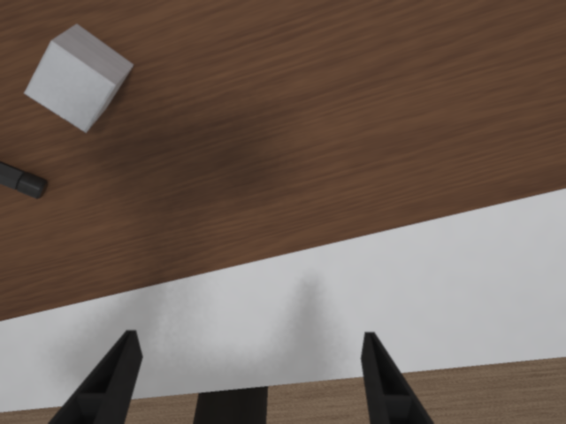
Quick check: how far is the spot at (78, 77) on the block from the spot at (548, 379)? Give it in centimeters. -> 210.2
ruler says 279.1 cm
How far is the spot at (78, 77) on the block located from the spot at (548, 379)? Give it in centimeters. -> 279.1
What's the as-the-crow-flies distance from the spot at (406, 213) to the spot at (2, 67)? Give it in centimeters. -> 23.7
